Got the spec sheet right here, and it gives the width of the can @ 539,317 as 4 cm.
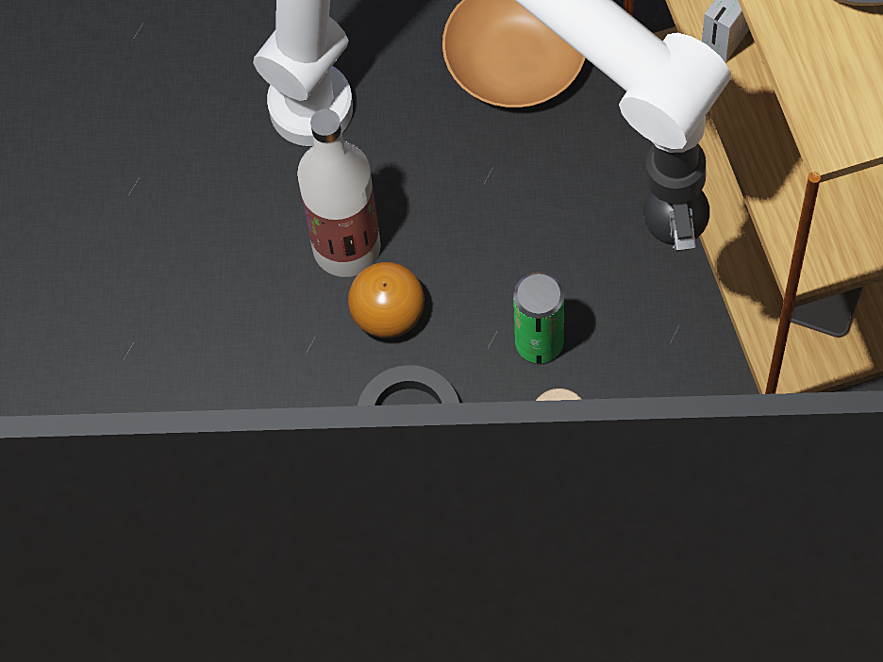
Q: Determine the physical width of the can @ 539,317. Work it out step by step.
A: True size = 4.0 cm (your figure)
Answer: 4.0 cm
